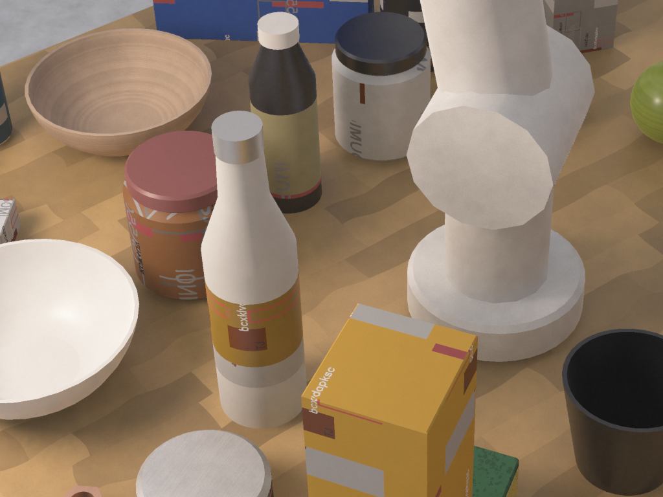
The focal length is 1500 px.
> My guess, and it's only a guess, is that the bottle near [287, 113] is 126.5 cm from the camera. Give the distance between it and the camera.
111.4 cm
